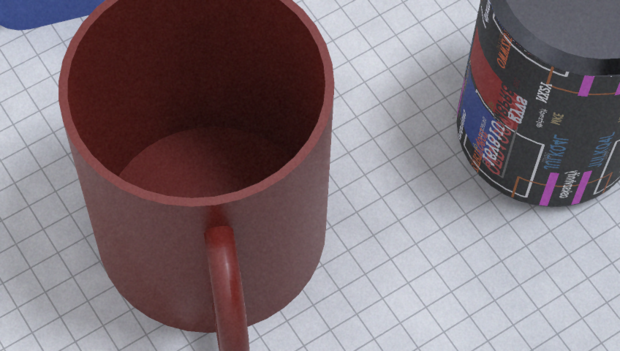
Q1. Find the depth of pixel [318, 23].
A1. I'd estimate 628 mm.

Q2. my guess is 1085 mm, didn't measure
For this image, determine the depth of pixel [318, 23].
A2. Somewhere near 628 mm.

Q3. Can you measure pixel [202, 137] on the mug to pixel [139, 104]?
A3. Close to 42 mm.

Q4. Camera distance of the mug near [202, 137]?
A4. Around 598 mm.

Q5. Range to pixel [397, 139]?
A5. 604 mm from the camera.

